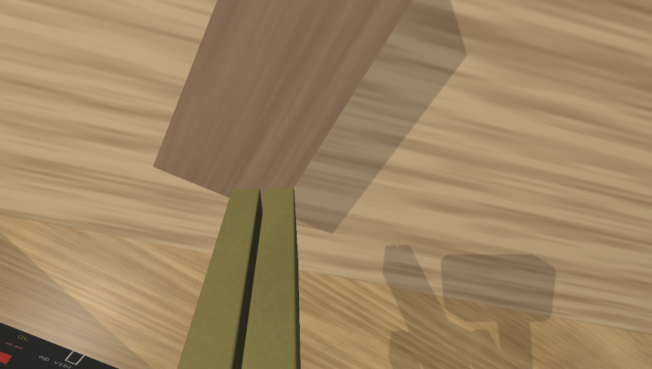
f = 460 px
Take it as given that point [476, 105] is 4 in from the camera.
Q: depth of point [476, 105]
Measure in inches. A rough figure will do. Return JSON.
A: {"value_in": 4}
